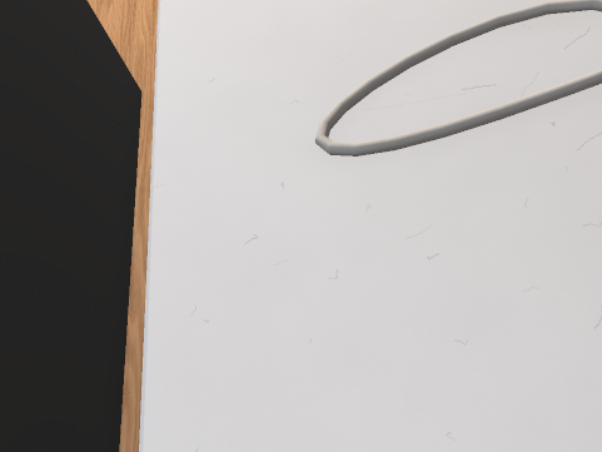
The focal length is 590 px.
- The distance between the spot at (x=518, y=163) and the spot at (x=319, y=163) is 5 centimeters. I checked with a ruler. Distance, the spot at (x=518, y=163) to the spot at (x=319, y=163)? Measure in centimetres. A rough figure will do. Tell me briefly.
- Straight line: 5 centimeters.
